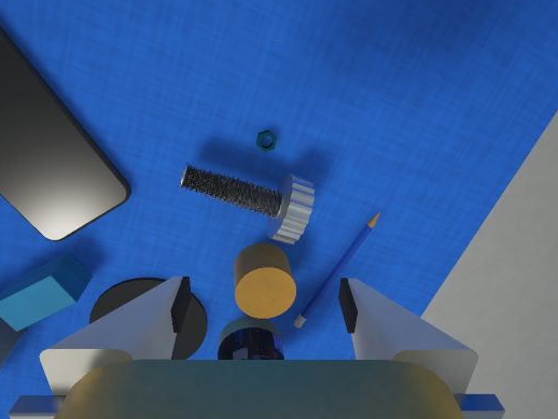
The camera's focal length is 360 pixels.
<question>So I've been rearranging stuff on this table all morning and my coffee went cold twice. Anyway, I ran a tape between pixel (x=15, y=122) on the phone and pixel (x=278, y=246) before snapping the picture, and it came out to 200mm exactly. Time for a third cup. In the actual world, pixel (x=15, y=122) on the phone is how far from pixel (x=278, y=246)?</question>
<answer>200mm</answer>
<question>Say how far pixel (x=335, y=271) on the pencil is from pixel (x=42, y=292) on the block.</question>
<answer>around 224mm</answer>
